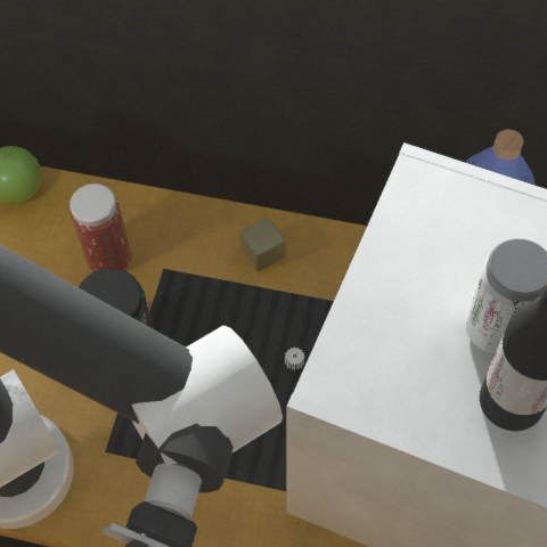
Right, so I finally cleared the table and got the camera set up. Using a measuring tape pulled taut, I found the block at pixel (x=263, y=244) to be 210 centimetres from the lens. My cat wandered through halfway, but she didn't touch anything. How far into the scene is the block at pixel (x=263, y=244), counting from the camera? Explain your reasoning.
Distance ≈ 210.0 cm (your figure)
Answer: 210.0 cm
